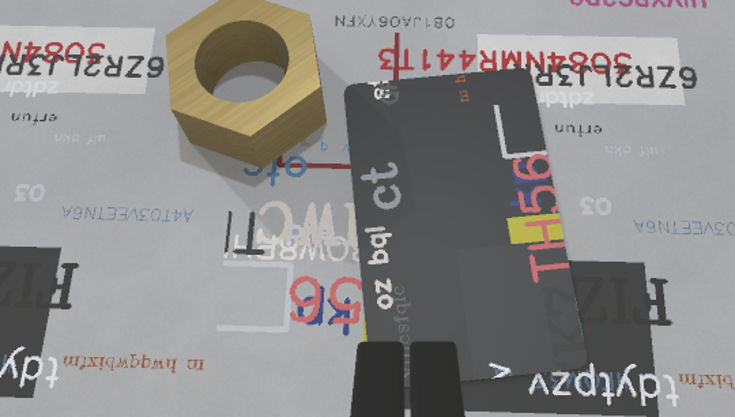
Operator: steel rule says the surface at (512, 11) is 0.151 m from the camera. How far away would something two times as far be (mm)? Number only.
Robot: 302
